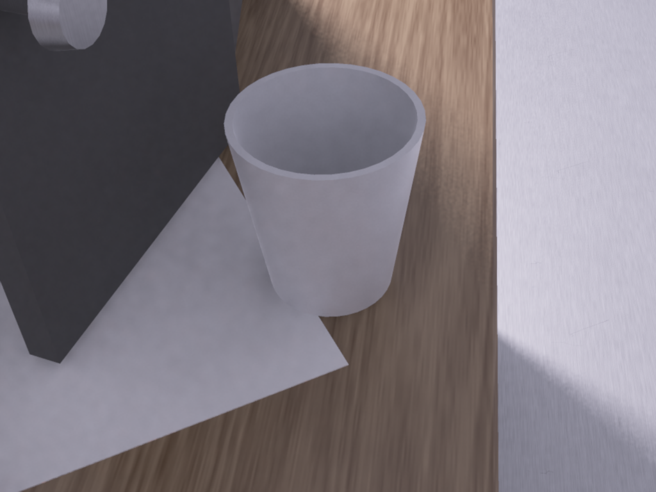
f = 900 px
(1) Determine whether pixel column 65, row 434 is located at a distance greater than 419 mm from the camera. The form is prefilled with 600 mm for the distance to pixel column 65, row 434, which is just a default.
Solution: No.
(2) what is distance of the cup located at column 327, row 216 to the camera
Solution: About 315 mm.
